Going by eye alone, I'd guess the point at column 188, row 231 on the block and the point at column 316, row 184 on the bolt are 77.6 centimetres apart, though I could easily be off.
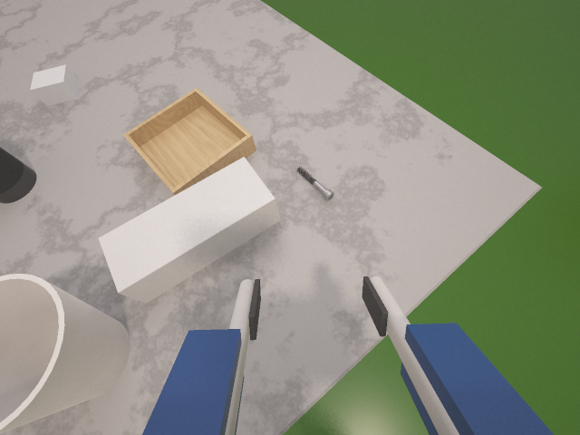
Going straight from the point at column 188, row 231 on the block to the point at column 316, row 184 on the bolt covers 11.4 centimetres.
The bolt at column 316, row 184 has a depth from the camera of 26.4 centimetres.
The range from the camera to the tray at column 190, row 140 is 30.5 centimetres.
